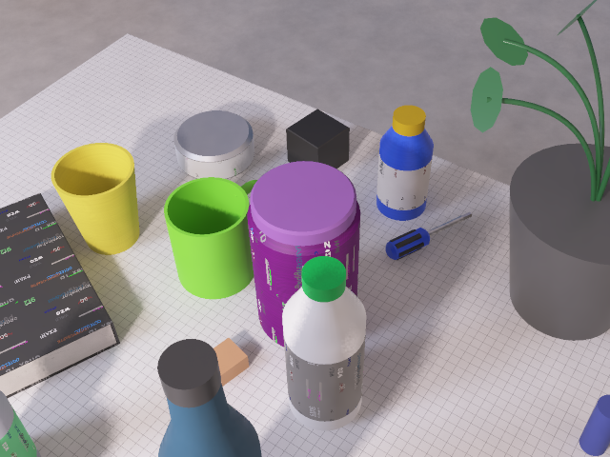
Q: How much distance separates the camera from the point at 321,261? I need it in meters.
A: 0.515 metres
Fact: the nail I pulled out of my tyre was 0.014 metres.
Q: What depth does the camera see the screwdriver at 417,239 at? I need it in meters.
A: 0.72 metres
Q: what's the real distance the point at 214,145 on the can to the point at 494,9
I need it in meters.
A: 1.715 metres
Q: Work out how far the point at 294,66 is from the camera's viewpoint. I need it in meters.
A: 2.092 metres
